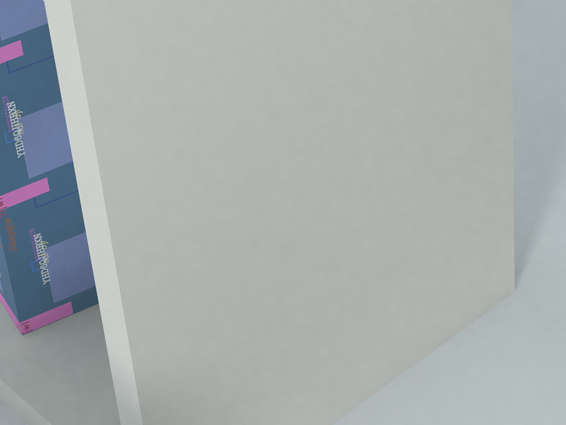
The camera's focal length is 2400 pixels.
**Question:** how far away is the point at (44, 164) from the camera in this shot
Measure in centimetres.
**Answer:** 98.3 centimeters

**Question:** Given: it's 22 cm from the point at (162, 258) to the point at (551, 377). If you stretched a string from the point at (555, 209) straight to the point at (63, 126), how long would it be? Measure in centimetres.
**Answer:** 24.5 centimeters

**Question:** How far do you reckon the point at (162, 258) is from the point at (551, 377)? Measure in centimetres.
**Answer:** 22 centimeters

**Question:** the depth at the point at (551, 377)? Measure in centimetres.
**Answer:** 101.6 centimeters

